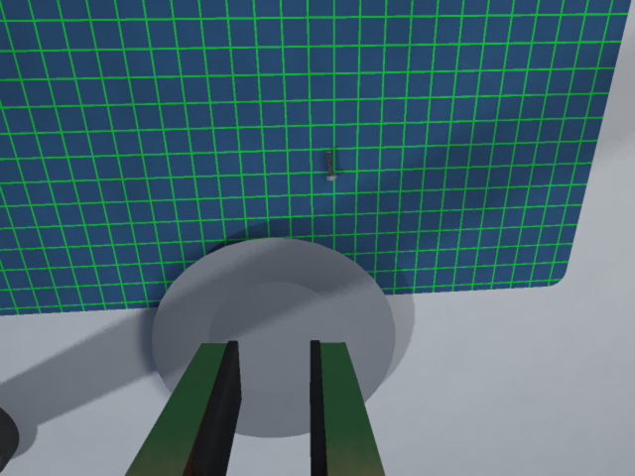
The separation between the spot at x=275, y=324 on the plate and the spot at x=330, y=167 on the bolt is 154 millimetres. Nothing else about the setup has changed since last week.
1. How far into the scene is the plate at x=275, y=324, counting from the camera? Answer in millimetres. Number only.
387
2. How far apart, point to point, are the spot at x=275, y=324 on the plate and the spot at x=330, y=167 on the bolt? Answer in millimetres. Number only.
154
